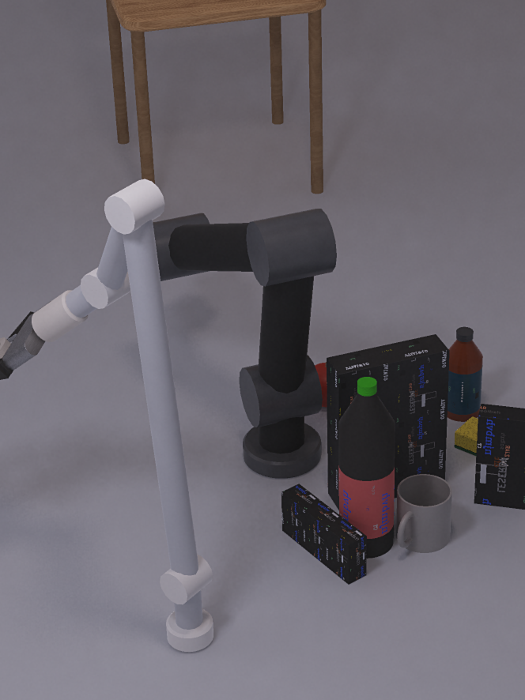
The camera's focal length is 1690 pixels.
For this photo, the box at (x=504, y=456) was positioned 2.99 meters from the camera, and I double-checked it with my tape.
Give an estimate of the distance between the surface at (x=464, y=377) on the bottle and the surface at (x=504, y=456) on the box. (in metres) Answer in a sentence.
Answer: The Euclidean distance from the surface at (x=464, y=377) on the bottle to the surface at (x=504, y=456) on the box measures 0.27 meters.
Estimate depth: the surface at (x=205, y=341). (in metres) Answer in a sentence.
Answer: The distance from the camera to the surface at (x=205, y=341) is 3.55 meters.
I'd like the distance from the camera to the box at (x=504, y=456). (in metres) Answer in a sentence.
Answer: The distance from the camera to the box at (x=504, y=456) is 2.99 meters.
